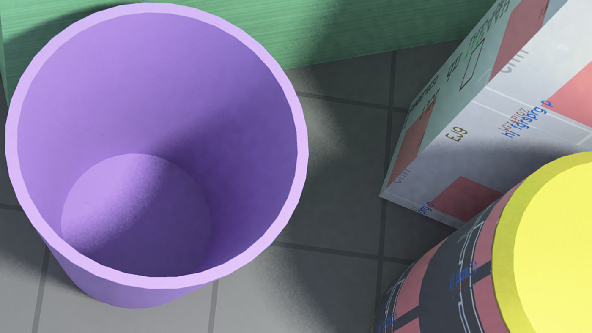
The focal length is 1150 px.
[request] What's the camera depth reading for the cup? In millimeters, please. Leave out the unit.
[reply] 390
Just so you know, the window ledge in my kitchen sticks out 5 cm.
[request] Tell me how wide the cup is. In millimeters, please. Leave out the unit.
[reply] 79
